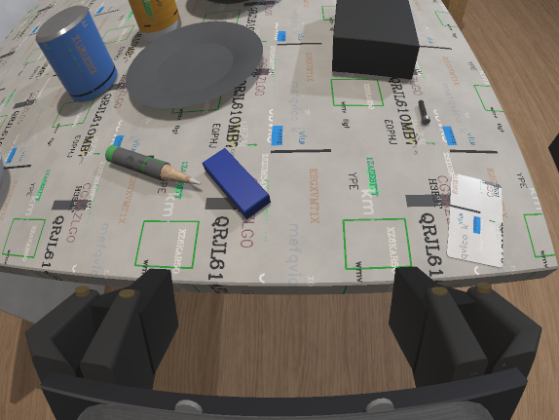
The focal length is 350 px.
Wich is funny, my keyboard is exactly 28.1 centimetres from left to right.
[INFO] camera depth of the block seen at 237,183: 29.9 centimetres.
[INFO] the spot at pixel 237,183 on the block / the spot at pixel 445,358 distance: 25 centimetres.
